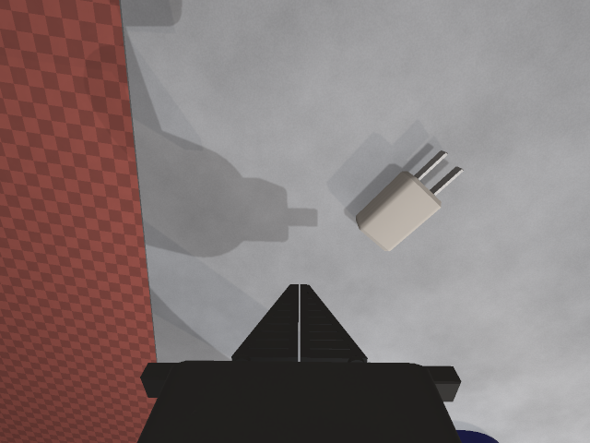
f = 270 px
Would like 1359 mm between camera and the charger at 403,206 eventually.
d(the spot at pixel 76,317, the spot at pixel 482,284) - 1352 mm
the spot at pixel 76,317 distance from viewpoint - 1058 mm
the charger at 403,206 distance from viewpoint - 143 mm
